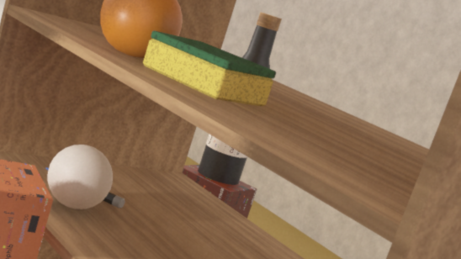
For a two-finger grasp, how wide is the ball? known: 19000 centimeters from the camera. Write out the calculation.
19000 centimeters can't be right, so I'll go by the picture.
Depth ≈ 64.9 cm
Edges: (48, 177), (112, 177)
Size in pixels = 112 − 48 = 64 px
Focal length ≈ 750 px
Actual size = depth × size in pixels ÷ focal length = 64.9 × 64 ÷ 750 = 5.5 cm
